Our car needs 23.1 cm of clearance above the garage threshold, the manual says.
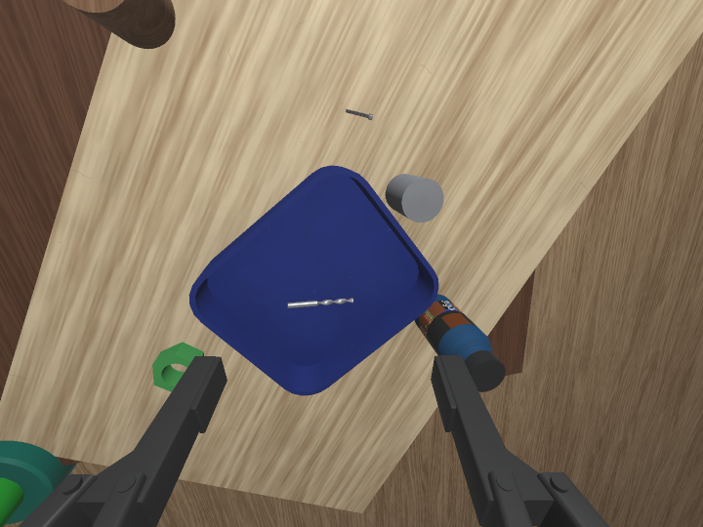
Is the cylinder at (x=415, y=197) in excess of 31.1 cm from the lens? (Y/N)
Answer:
N
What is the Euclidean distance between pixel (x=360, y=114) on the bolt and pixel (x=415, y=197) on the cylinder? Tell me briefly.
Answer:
roughly 8.4 cm
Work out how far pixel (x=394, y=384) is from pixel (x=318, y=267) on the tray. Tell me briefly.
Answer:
About 17.1 cm, straight-line.
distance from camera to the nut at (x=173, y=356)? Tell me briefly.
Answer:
The camera is 28.4 cm from the nut at (x=173, y=356).
